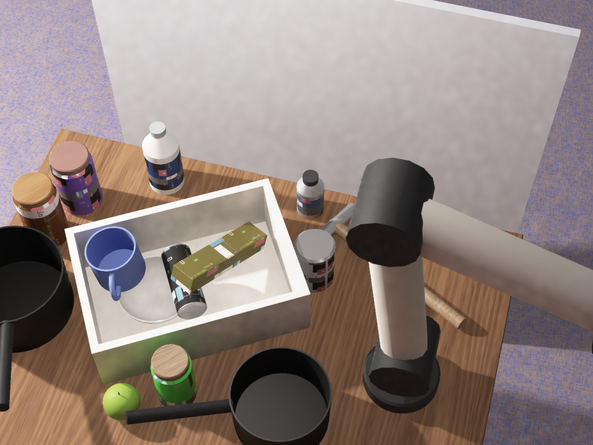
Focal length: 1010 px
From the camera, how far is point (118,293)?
180 centimetres

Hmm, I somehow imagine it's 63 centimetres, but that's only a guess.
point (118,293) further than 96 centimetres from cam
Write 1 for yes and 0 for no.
1

